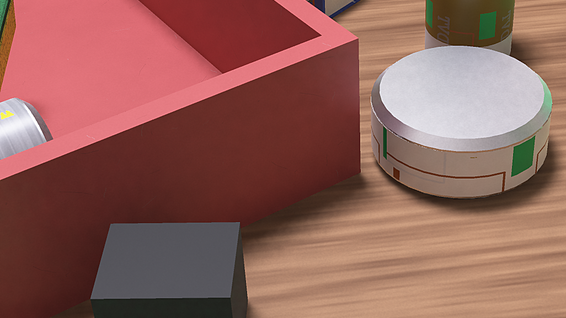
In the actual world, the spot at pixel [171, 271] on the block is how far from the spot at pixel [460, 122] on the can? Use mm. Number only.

155

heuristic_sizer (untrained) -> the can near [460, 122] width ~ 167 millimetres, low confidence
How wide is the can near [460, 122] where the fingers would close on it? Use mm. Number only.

82

